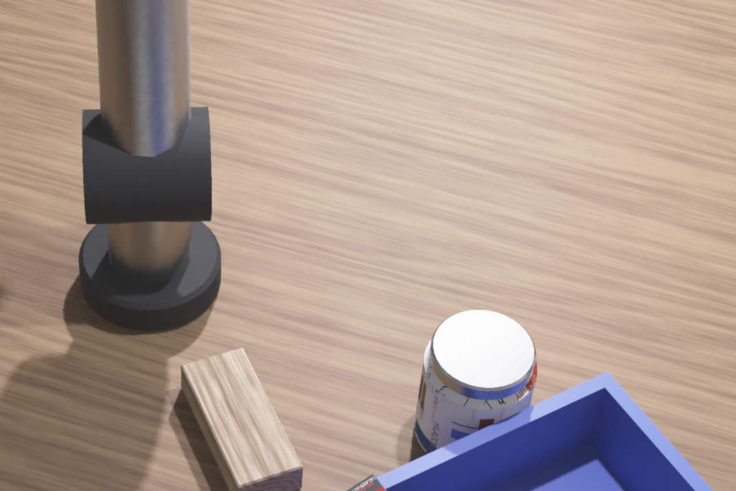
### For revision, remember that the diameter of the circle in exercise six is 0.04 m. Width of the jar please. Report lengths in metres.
0.1

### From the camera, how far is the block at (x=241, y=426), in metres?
1.36

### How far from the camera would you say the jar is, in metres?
1.3

